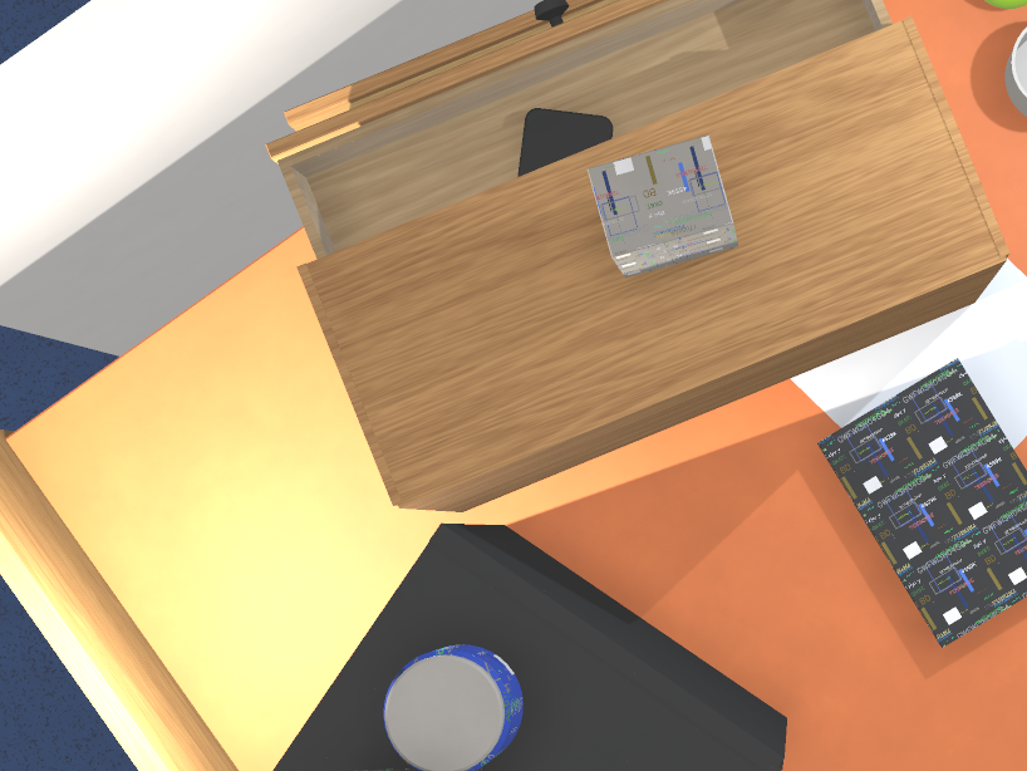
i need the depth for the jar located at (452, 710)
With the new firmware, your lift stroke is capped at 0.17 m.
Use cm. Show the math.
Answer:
Physical size ~ 10.0 cm
Endpoints: (390, 741), (516, 678)
Size in pixels = sqrt((516 - 390)**2 + (741 - 678)**2) = 141 px
Focal length ~ 2800 px
Distance from the camera = focal length * physical size / size in pixels = 2800 * 10.0 / 141 = 198.6 cm
